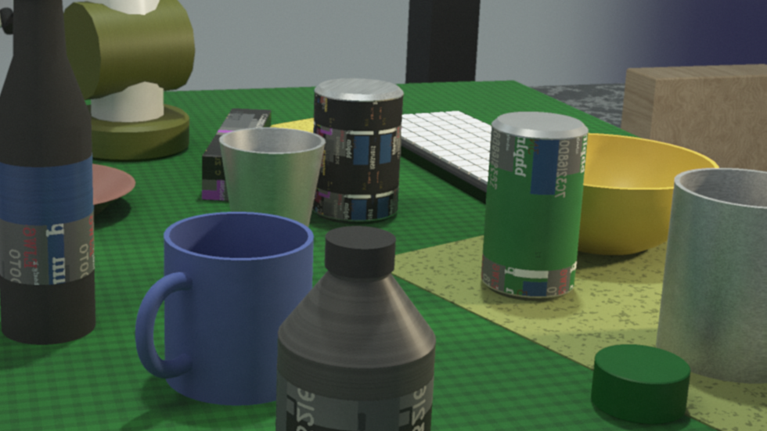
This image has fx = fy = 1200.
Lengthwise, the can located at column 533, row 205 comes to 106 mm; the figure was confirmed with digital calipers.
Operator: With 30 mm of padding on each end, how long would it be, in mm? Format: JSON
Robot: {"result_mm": 166}
